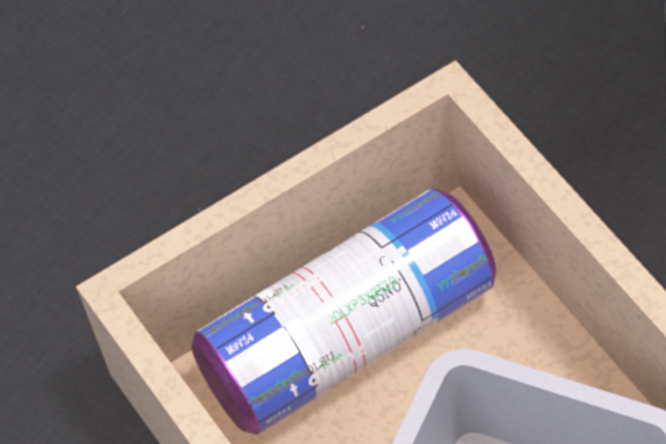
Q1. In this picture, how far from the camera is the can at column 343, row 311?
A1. The depth is 40.9 inches.

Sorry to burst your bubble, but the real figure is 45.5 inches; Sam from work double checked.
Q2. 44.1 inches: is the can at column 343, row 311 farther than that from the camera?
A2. Yes.

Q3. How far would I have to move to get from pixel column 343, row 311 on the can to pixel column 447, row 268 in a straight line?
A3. I get 2.2 inches.

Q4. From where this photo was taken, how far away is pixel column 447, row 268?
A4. That's 46 inches.

